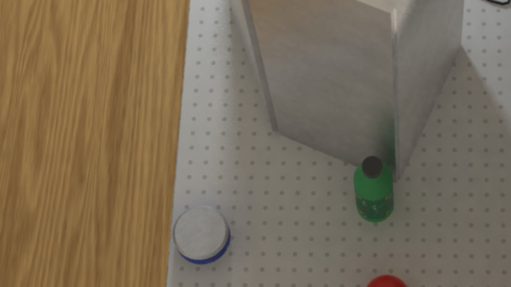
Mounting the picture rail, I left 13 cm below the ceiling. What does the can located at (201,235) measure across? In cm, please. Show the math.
Depth ~ 215.5 cm
Endpoints: (176, 247), (226, 222)
Apparent size = sqrt((226 - 176)**2 + (247 - 222)**2) = 56 px
Focal length ~ 1430 px
True size = depth * apparent size / focal length = 215.5 * 56 / 1430 = 8.4 cm
